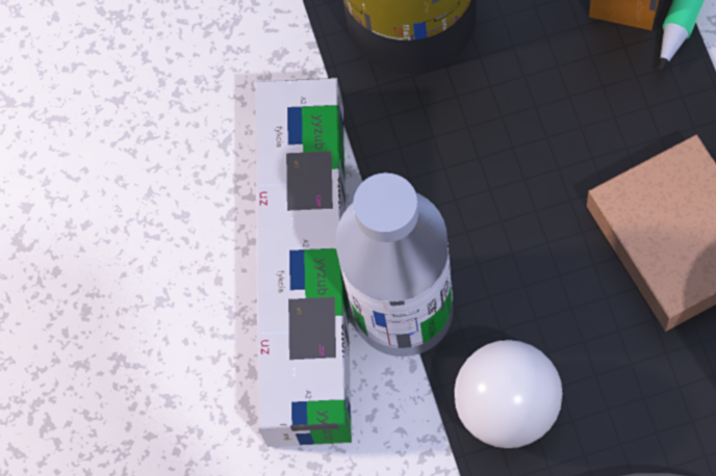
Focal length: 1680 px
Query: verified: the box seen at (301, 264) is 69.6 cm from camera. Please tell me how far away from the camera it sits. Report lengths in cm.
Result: 69.6
